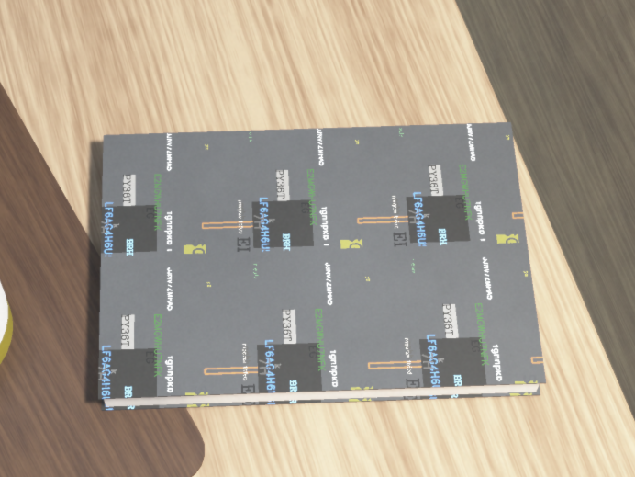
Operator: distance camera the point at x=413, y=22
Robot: 0.755 m
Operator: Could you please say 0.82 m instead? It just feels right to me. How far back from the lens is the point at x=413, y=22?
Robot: 0.755 m
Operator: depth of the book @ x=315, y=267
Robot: 0.669 m
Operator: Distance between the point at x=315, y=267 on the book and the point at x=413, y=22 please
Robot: 0.162 m
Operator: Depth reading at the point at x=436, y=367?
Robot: 0.648 m
